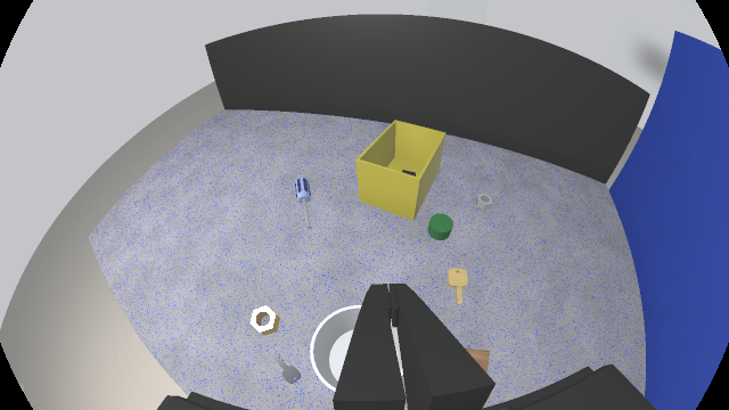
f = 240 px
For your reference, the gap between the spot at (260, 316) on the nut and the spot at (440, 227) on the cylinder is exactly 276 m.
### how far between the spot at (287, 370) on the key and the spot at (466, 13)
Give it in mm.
2892 mm

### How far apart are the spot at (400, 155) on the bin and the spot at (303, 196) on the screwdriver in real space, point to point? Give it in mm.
210 mm

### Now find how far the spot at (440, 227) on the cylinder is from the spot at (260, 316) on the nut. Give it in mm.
About 276 mm, going by the photo. Is 276 m a typo?

